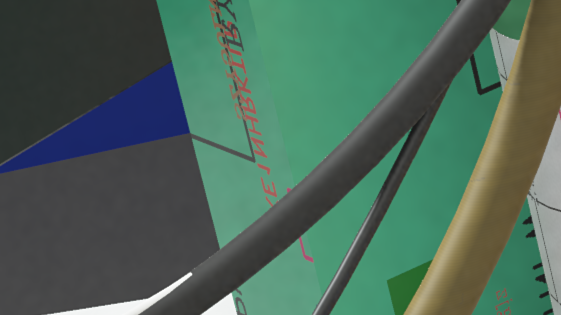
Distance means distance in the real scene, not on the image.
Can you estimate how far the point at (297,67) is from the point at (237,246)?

roughly 311 mm

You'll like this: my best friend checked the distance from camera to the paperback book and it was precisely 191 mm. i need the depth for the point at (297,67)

1204 mm or so.

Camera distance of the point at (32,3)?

Maybe 1365 mm.

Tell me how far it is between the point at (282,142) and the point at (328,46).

About 29 mm apart.

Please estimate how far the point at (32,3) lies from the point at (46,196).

Straight line: 2221 mm.

